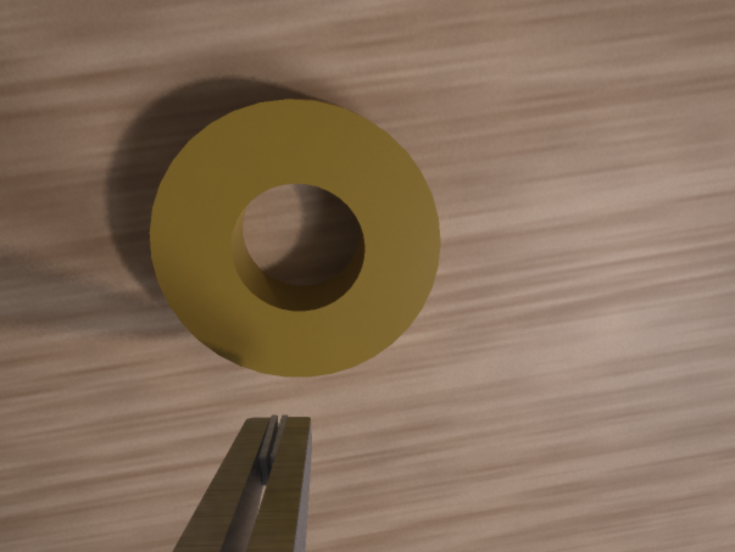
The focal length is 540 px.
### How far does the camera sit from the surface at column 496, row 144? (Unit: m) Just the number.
0.144

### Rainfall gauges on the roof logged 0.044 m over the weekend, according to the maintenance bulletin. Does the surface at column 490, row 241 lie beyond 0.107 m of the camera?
yes

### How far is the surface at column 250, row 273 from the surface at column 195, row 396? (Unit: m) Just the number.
0.047

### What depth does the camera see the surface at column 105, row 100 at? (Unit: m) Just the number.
0.134

